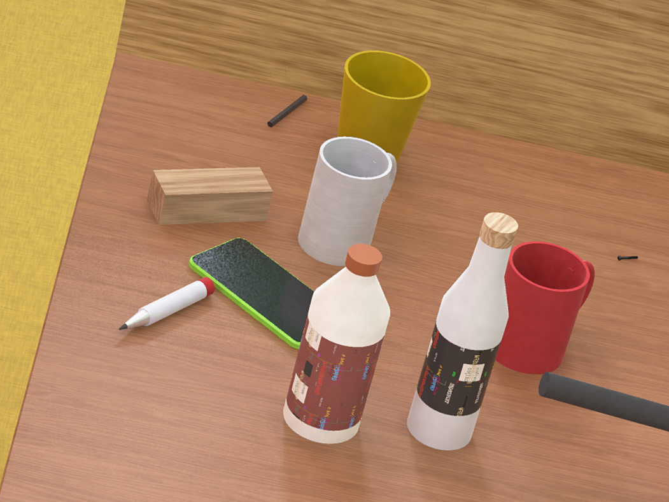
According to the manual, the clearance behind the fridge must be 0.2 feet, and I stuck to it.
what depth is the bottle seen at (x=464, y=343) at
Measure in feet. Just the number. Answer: 8
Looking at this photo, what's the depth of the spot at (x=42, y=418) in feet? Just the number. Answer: 8
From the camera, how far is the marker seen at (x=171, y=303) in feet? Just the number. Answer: 9
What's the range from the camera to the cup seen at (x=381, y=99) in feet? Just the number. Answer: 9
